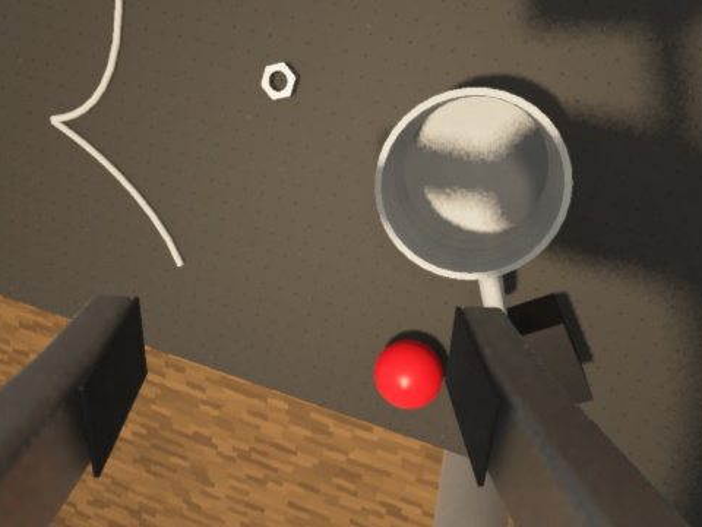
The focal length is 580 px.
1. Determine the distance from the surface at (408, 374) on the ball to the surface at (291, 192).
About 137 mm
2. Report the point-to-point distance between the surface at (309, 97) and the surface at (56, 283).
About 249 mm
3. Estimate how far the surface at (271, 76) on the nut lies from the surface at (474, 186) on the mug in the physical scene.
About 140 mm
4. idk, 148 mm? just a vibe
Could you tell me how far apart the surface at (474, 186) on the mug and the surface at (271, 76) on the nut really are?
About 140 mm
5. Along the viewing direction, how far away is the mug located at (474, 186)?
About 345 mm
